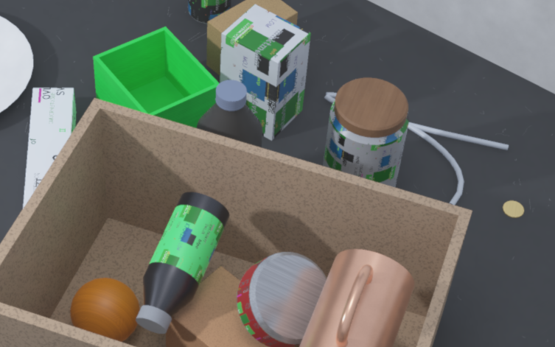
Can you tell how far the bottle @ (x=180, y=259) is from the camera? around 1.094 metres
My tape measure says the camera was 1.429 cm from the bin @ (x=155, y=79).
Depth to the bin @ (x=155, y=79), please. Roughly 1.429 metres. The 1.429 cm figure must have the wrong number or unit.
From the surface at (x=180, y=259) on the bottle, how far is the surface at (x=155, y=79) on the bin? around 0.389 metres
